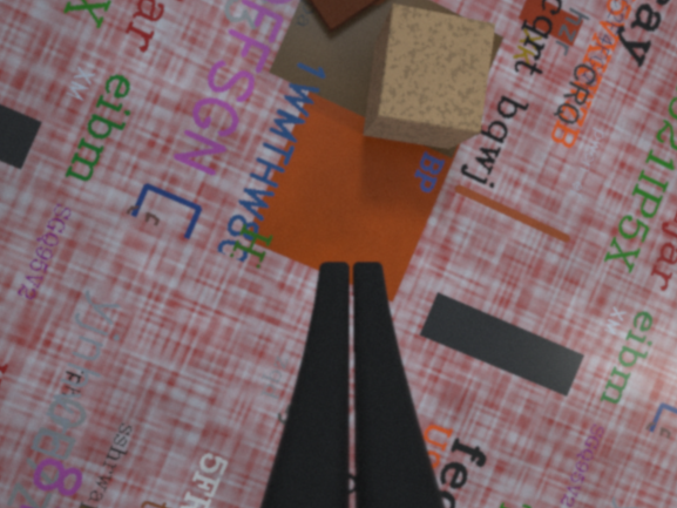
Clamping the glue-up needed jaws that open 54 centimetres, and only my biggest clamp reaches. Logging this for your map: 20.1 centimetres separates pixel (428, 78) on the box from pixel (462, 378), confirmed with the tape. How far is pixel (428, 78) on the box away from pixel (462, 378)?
20.1 centimetres
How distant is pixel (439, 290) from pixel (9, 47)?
31.1 centimetres
